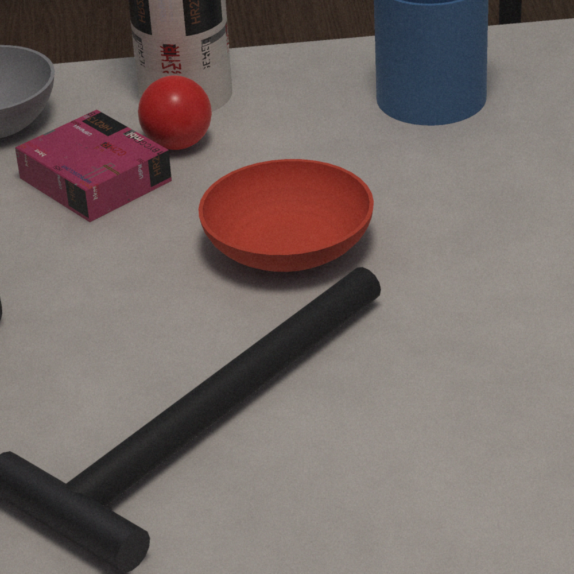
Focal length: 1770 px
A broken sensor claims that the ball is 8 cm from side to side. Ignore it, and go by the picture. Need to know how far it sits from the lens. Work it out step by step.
Real size ≈ 5.5 cm
Edge pixels: (143, 94), (206, 129)
Apparent size = sqrt((206 - 143)^2 + (129 - 94)^2) = 72 px
Depth = focal length * real size / apparent size = 1770 * 5.5 / 72 = 135.2 cm
